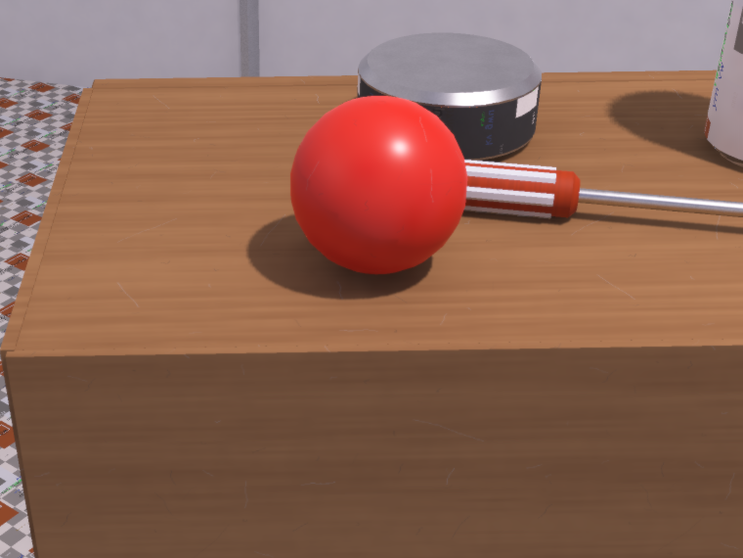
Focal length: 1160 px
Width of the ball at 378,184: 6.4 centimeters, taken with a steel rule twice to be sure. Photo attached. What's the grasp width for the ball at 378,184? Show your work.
Actual span = 6.4 cm (as stated)
No estimate is needed, so the answer is 6.4 cm.
